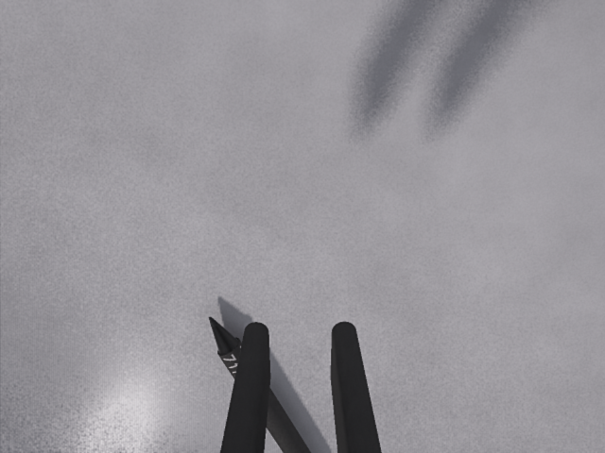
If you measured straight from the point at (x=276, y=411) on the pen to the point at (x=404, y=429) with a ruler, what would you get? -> around 6.6cm
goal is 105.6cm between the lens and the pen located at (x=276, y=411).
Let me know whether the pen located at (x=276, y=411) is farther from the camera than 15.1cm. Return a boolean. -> true
